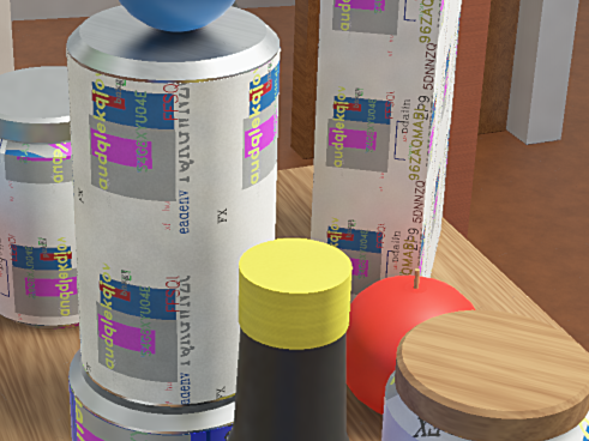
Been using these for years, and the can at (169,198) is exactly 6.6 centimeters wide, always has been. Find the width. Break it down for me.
Actual size = 6.6 cm (given)
No estimate is needed, so the answer is 6.6 cm.
